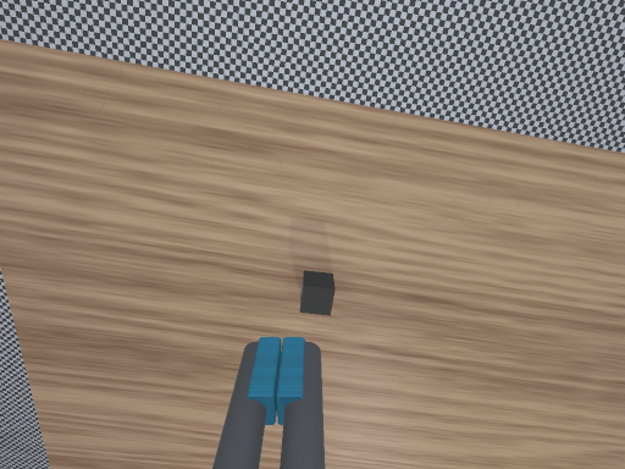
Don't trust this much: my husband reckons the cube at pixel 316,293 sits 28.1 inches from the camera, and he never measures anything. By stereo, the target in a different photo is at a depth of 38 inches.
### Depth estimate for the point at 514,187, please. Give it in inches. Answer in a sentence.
The depth of the point at 514,187 is 10.1 inches.

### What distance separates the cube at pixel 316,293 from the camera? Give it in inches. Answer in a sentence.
The depth of the cube at pixel 316,293 is 10.3 inches.

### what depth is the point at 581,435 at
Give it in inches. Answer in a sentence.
Relative to the camera, the point at 581,435 sits at a depth of 14.7 inches.

